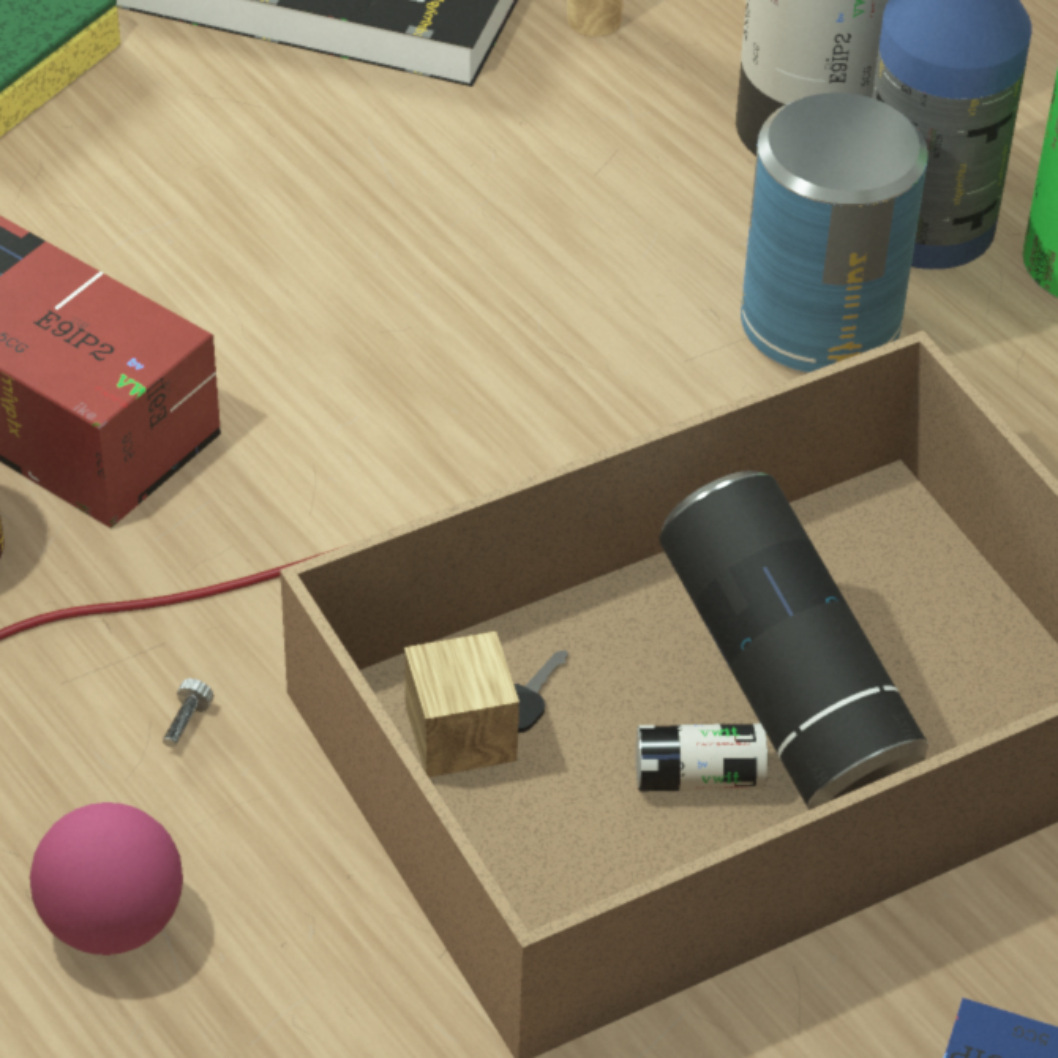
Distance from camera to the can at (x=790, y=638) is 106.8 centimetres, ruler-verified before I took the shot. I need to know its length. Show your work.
Distance ≈ 106.8 cm (as stated)
Endpoints: (706, 486), (872, 783)
Size in the image = √((872 - 706)² + (783 - 486)²) = 340 px
Focal length ≈ 3020 px
Actual size = distance · size in the image / focal length = 106.8 · 340 / 3020 = 12.0 cm
